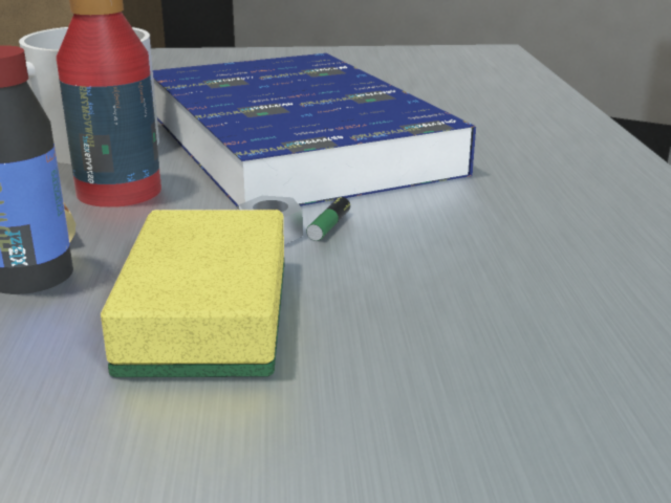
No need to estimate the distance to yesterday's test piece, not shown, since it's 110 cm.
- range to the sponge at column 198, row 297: 34 cm.
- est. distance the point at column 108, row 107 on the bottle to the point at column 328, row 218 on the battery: 15 cm.
